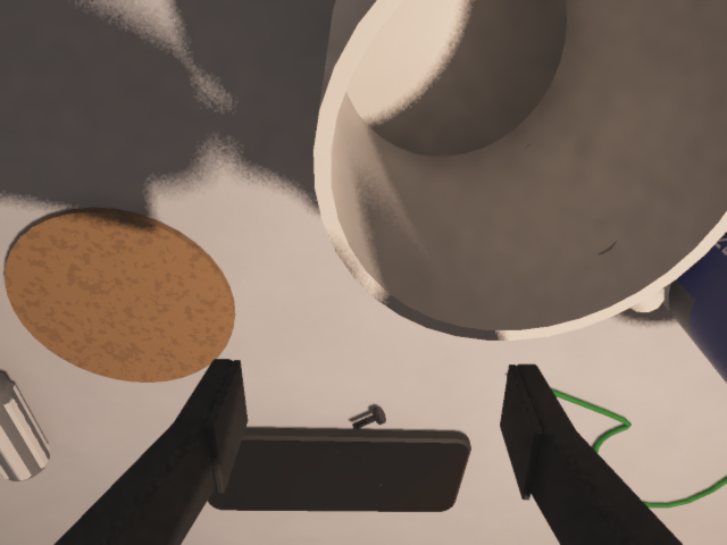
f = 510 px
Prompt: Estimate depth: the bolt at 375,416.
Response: approx. 10.9 inches

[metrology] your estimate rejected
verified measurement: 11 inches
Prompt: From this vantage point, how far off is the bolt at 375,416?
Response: 11 inches

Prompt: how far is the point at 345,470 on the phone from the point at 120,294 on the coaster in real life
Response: approx. 6.5 inches

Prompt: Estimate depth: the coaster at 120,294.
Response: approx. 9.1 inches

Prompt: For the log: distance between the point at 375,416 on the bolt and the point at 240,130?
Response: approx. 6.6 inches

